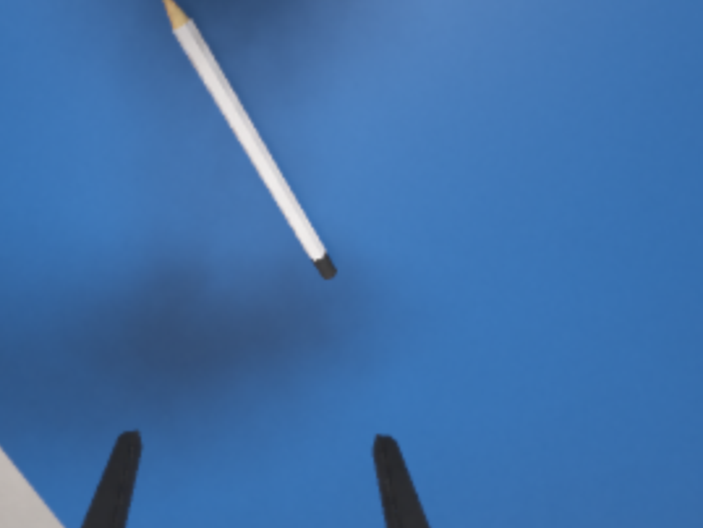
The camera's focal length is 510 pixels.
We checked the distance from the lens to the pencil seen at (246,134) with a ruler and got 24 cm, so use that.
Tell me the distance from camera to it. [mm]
240 mm.
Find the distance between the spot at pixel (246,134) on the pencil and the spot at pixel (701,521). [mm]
548 mm.
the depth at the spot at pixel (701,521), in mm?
531 mm.
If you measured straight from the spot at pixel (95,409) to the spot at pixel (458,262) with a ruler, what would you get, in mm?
287 mm.
